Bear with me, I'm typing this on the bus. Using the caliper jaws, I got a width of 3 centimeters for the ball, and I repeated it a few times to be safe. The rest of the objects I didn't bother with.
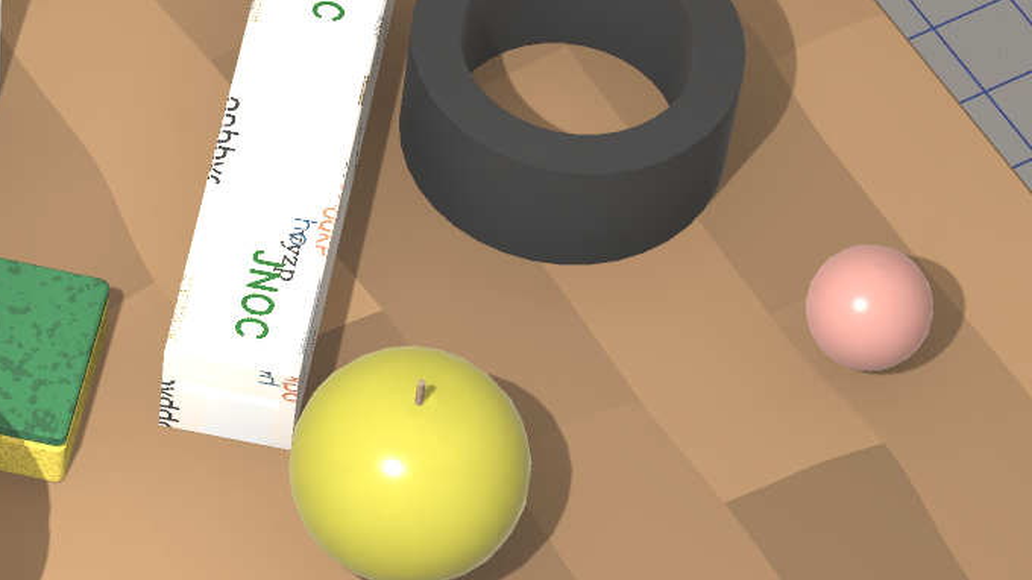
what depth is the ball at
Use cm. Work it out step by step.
Actual span: about 3.0 cm (as stated)
Edge pixels: (806, 307), (932, 307)
Span in pixels = 932 - 806 = 126 px
Focal length: about 5380 px
Depth = focal length * actual span / span in pixels = 5380 * 3.0 / 126 = 128.1 cm
